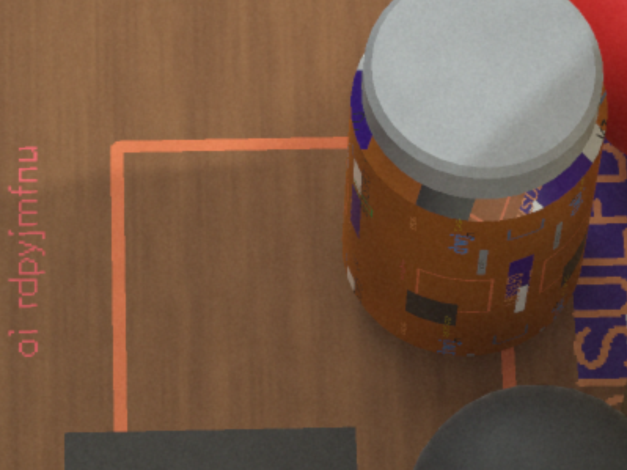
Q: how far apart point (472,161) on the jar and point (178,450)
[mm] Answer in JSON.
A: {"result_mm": 130}
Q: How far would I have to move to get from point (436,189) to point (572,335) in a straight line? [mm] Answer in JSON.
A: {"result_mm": 101}
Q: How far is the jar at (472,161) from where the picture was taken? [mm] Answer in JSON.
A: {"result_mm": 1037}
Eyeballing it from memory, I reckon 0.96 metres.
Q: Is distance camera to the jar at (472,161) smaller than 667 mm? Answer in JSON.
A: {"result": false}
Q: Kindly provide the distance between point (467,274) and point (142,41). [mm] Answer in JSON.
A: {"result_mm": 137}
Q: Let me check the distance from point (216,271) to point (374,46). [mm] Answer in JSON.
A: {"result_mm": 112}
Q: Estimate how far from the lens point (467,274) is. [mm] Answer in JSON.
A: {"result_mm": 1079}
